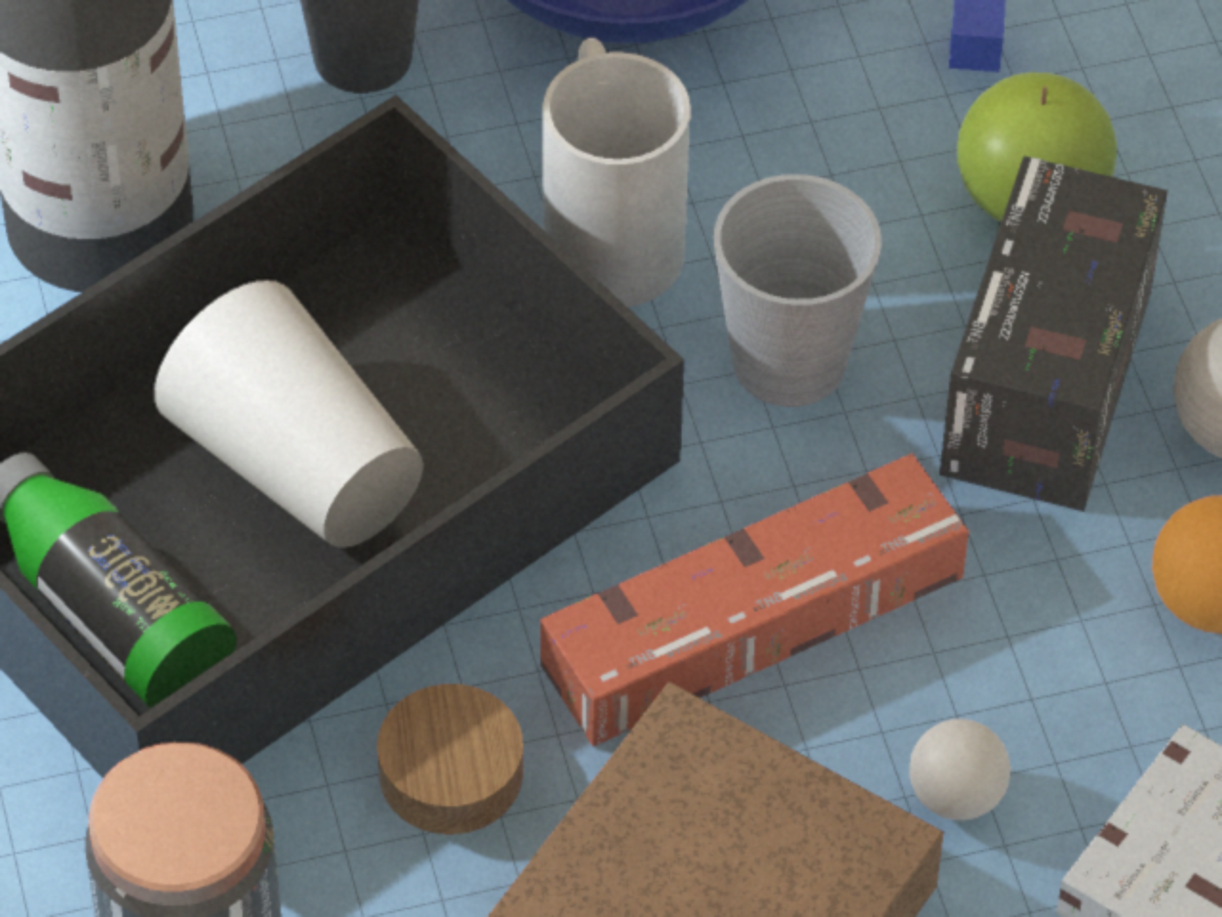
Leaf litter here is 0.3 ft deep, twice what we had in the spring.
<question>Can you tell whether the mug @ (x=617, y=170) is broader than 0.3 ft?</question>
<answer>No.</answer>
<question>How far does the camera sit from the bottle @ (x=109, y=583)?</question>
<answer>Approx. 6.5 ft.</answer>
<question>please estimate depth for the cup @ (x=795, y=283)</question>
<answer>Approx. 7 ft.</answer>
